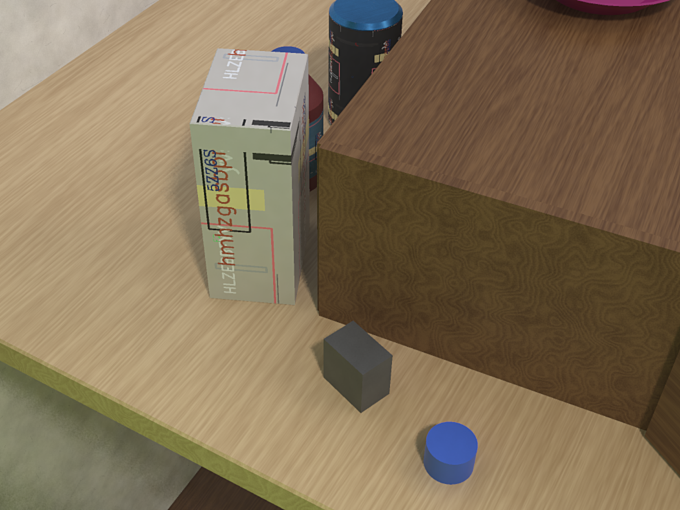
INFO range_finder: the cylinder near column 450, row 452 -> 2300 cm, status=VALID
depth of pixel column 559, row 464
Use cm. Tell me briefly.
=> 62.5 cm, roughly.
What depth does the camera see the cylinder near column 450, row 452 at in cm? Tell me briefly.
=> That 2300 cm doesn't fit this picture. I'd estimate 60.3 cm.
